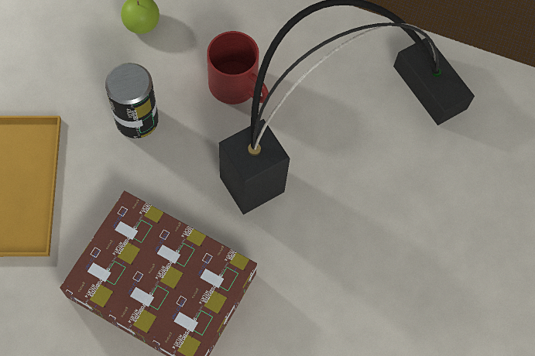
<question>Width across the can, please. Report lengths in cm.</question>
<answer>6.3cm</answer>
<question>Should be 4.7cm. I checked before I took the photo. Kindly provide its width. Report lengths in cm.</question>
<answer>4.7cm</answer>
